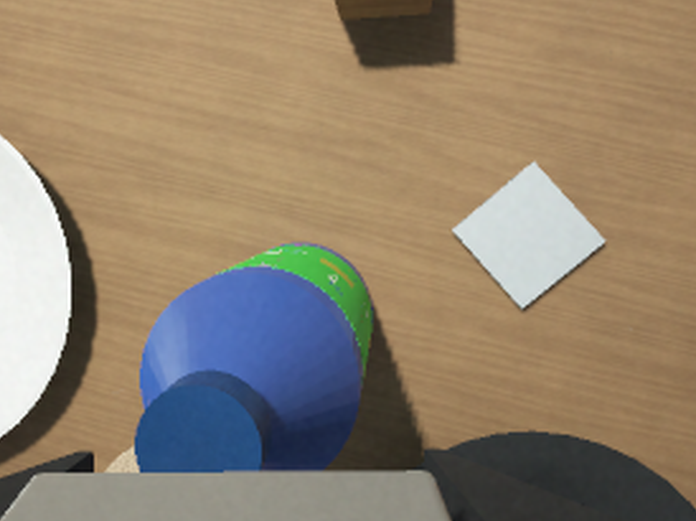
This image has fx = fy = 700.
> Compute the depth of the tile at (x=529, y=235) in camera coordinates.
The depth of the tile at (x=529, y=235) is 12.7 in.
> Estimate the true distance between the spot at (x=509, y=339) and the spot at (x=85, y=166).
The vector from the spot at (x=509, y=339) to the spot at (x=85, y=166) has a length of 8.7 in.
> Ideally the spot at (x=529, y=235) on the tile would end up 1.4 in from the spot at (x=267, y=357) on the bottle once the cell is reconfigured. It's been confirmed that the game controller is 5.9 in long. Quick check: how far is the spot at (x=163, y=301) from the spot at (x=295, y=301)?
The vector from the spot at (x=163, y=301) to the spot at (x=295, y=301) has a length of 6.2 in.
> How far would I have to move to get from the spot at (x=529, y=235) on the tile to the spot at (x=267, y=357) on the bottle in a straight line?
As the crow flies, the spot at (x=529, y=235) on the tile to the spot at (x=267, y=357) on the bottle is 6.8 in.
